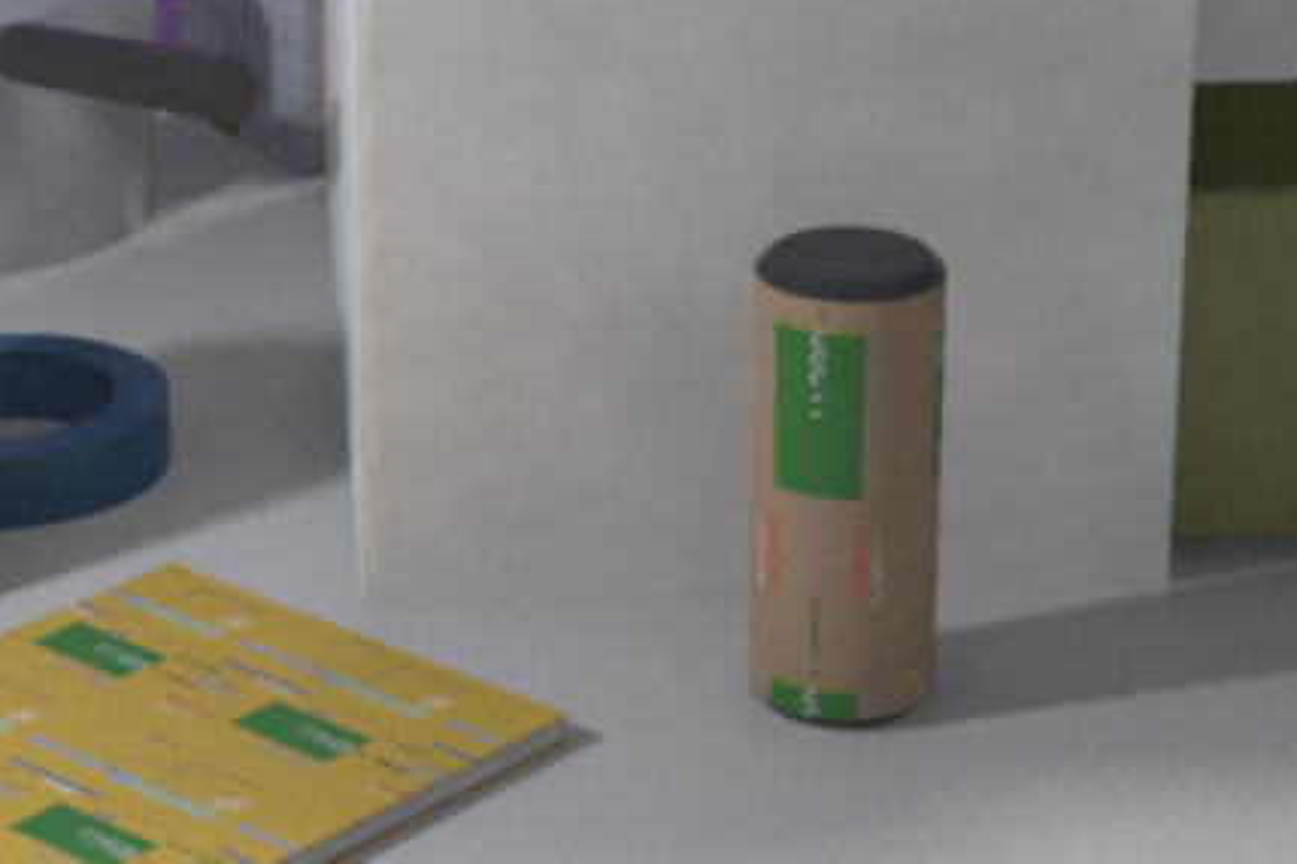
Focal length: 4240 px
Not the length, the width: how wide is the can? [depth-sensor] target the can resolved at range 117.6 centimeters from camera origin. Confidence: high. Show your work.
Distance from the camera = 117.6 cm (as stated)
Endpoints: (753, 476), (938, 481)
Size in pixels = √((938 - 753)² + (481 - 476)²) = 185 px
Physical size = distance from the camera · size in pixels / focal length = 117.6 · 185 / 4240 = 5.1 cm
